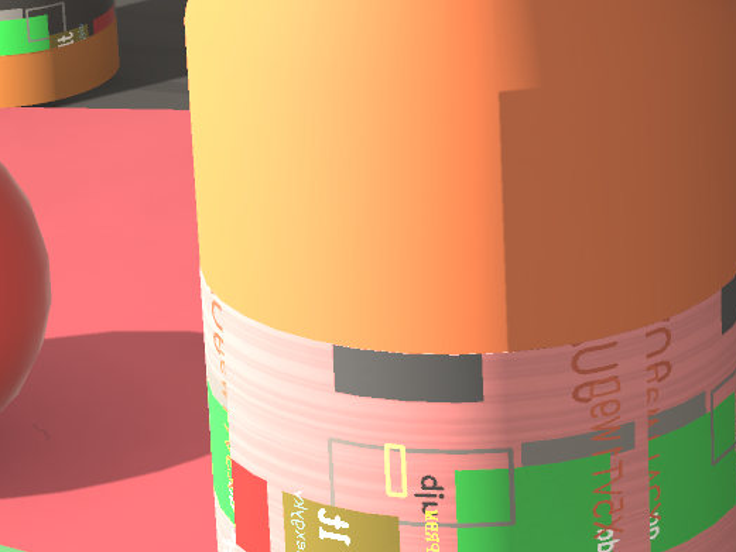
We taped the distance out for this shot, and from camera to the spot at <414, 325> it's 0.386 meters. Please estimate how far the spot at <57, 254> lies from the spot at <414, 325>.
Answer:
0.353 meters
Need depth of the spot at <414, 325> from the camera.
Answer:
0.386 meters
